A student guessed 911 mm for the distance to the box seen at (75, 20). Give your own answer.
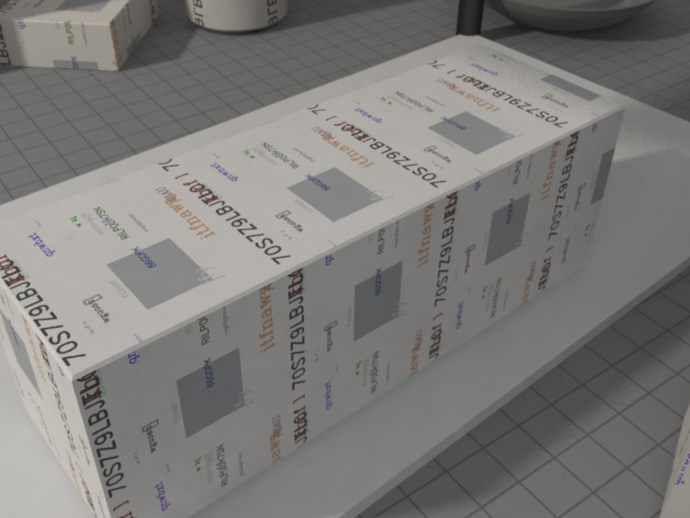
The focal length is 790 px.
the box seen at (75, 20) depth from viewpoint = 443 mm
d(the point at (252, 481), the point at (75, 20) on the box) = 316 mm
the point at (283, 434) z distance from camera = 232 mm
